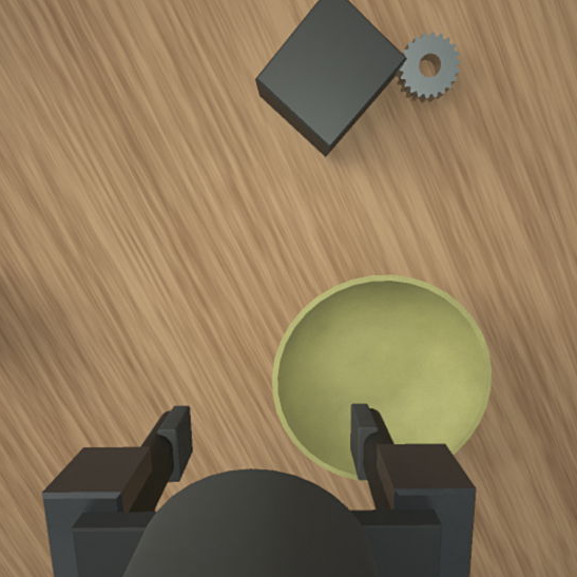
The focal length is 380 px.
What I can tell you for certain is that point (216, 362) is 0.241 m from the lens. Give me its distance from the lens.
0.241 m
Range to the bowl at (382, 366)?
0.236 m
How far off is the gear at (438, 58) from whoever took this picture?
0.203 m
